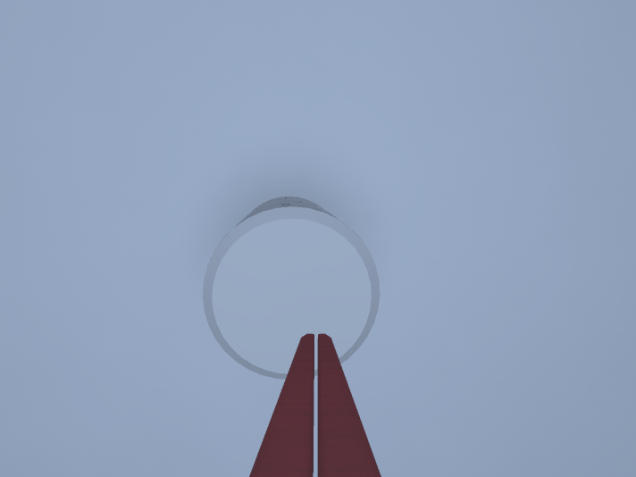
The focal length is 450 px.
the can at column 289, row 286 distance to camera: 16.4 cm
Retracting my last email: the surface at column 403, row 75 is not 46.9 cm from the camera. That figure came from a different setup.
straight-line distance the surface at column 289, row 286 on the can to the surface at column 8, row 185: 20.8 cm
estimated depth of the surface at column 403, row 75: 27.8 cm
